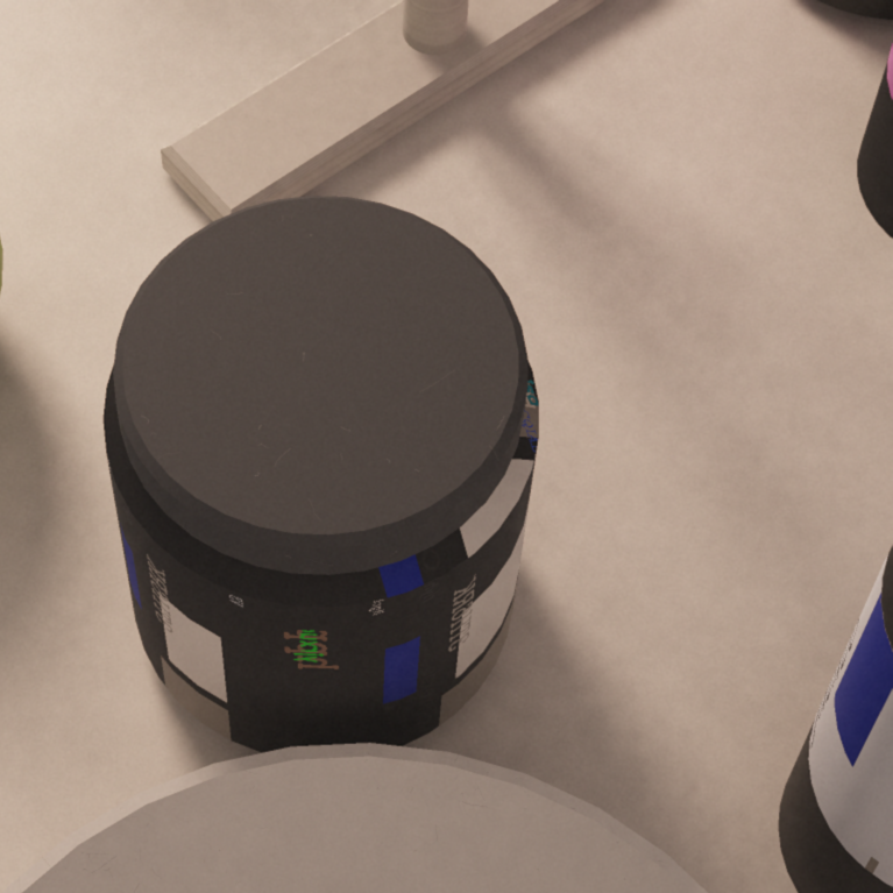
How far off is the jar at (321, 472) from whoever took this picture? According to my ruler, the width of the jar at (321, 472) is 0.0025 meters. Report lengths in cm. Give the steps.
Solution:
0.0025 meters can't be right, so I'll go by the picture.
True span ≈ 8.6 cm
Opposite edges: (112, 483), (535, 461)
Span in the image = sqrt((535 - 112)^2 + (483 - 461)^2) = 424 px
Focal length ≈ 2340 px
Depth = focal length * true span / span in the image = 2340 * 8.6 / 424 = 47.5 cm
